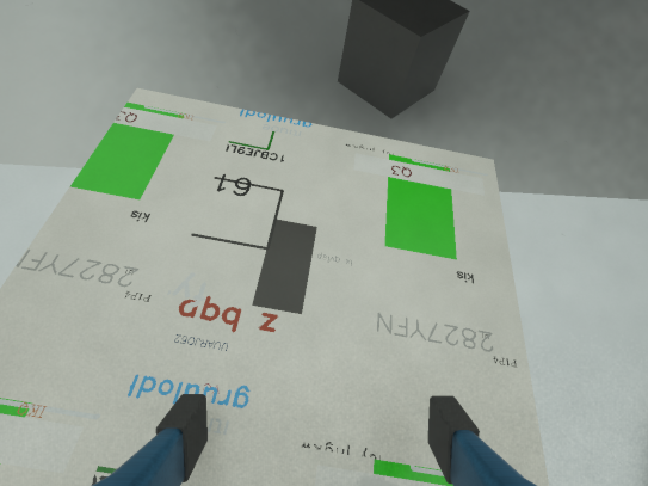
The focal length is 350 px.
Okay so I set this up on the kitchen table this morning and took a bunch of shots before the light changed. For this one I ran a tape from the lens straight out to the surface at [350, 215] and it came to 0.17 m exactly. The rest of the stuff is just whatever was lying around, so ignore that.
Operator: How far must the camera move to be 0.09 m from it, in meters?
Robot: 0.08 m.
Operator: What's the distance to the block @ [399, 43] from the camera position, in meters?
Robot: 0.186 m.
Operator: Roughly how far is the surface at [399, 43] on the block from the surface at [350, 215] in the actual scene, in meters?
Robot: 0.095 m.
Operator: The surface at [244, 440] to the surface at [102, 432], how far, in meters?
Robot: 0.045 m.
